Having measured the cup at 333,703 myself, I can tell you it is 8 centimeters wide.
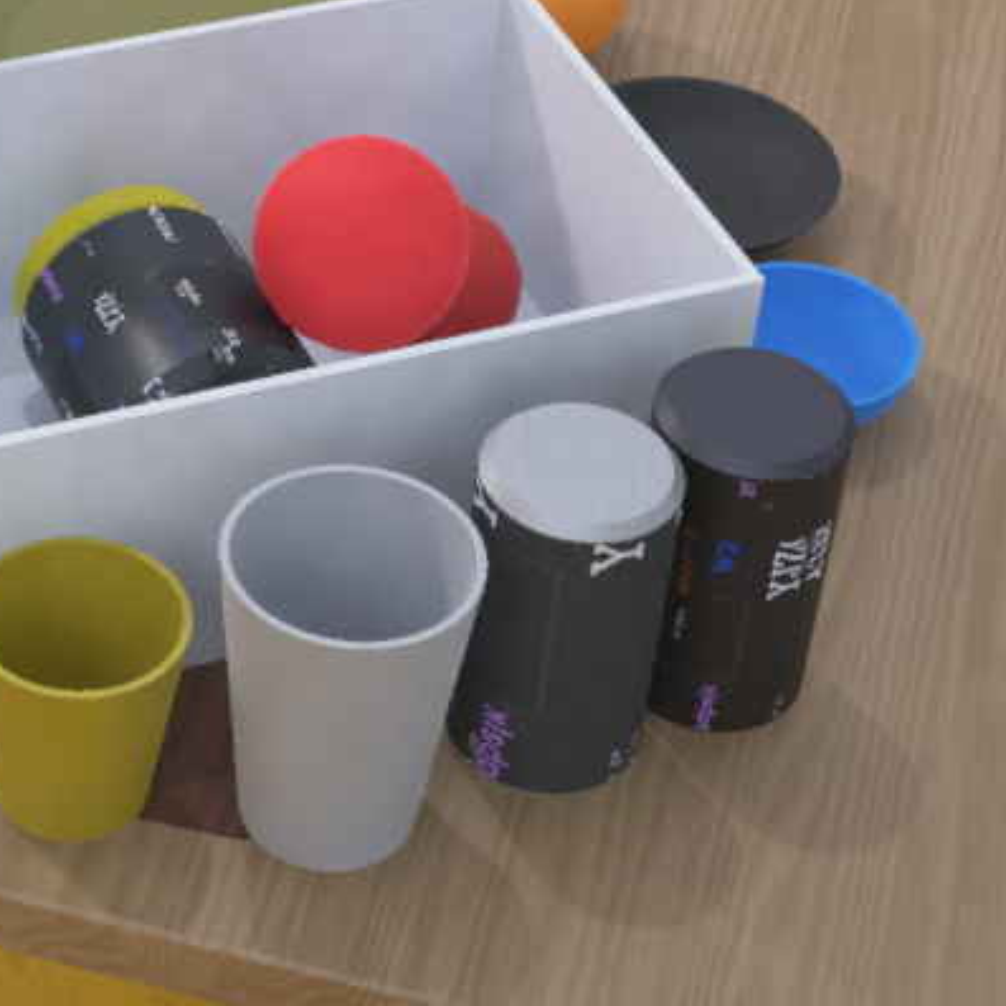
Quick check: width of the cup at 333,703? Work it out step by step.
Actual span ≈ 8.0 cm, as given
Answer: 8.0 cm
